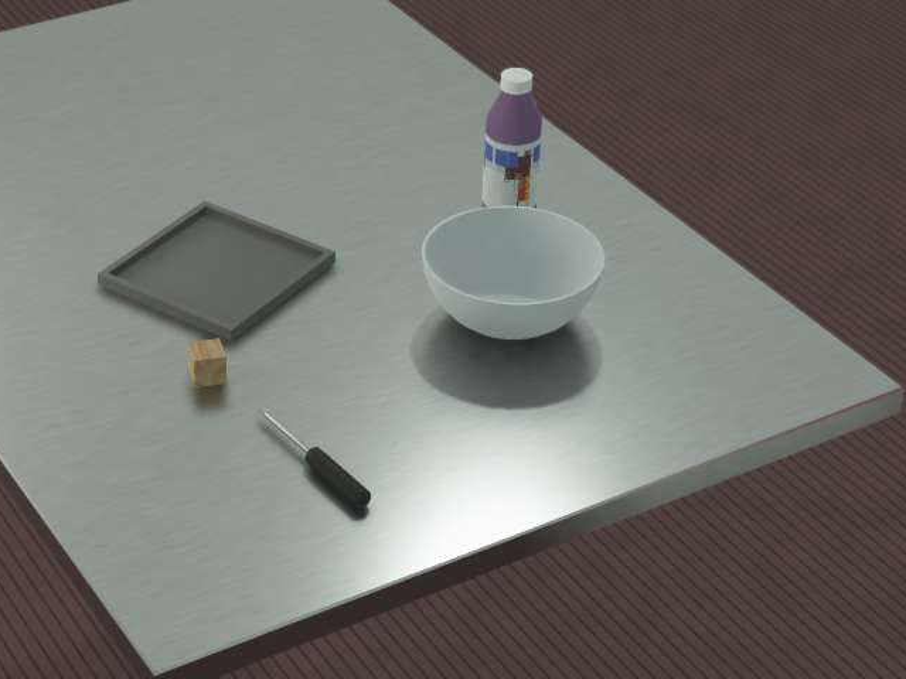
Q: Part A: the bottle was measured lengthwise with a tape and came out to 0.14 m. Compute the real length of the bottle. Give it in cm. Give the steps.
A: Actual span = 14.0 cm (your figure)
Answer: 14.0 cm
